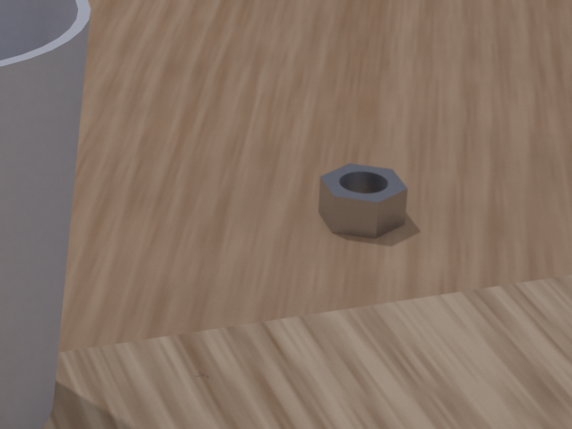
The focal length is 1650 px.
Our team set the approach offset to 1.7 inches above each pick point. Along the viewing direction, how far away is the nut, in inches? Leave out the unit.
21.1

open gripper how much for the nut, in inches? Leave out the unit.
1.2

